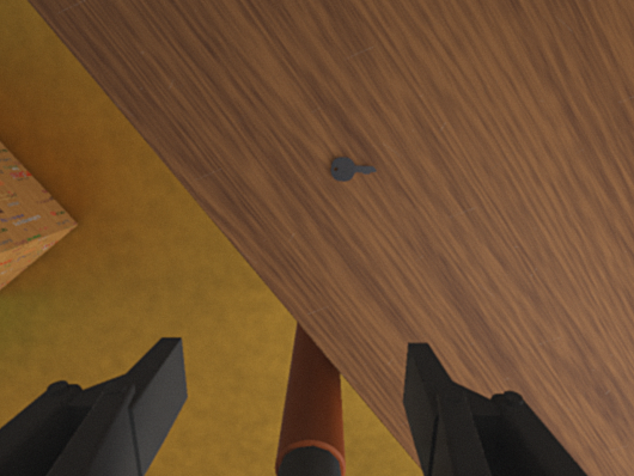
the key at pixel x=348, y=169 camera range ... 0.403m.
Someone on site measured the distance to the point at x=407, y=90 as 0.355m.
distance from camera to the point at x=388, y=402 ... 0.44m.
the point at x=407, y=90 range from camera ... 0.355m.
